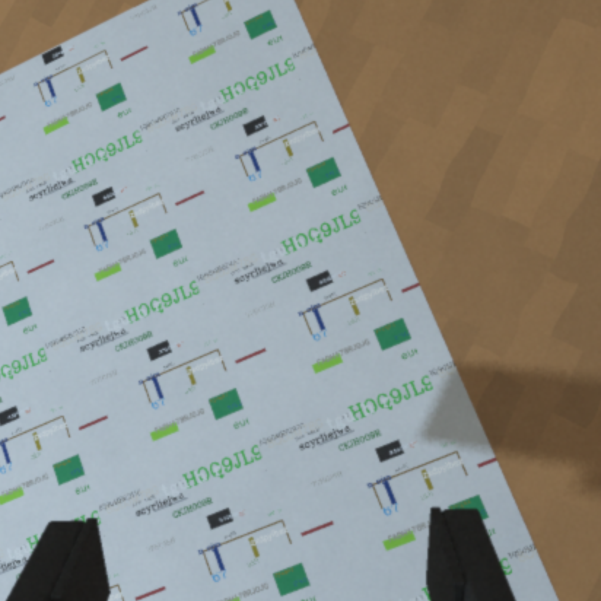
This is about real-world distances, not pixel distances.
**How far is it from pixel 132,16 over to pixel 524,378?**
approx. 21.6 centimeters

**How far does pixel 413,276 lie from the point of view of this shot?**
approx. 23.6 centimeters

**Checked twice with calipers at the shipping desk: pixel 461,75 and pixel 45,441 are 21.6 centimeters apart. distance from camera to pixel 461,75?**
approx. 24.6 centimeters

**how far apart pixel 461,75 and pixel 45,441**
21.6 centimeters

